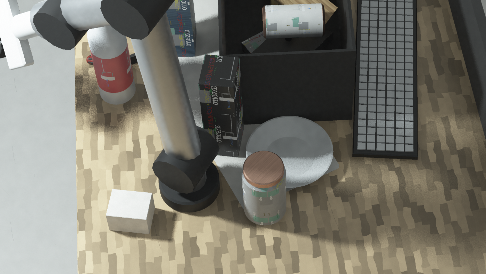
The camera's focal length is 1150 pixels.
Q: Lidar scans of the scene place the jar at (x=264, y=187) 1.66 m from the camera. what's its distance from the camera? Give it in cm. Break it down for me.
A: Depth ≈ 166.0 cm (as stated)
There's nothing to calculate: the depth is 166.0 cm.
